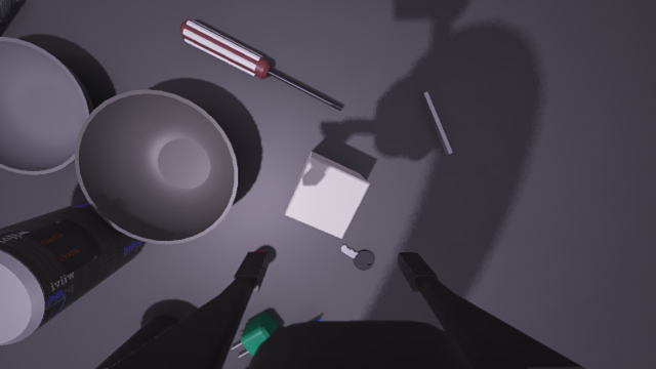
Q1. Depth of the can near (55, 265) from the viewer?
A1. 18 centimetres

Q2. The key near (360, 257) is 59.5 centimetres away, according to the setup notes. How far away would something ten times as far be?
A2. 595 centimetres

